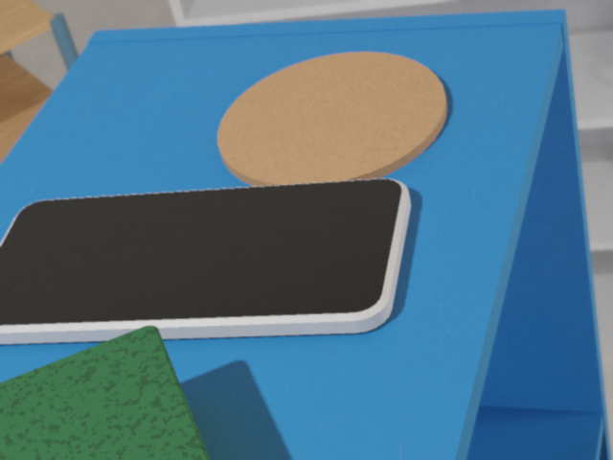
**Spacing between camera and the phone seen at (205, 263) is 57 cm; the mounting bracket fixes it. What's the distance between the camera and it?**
The depth is 57 cm.

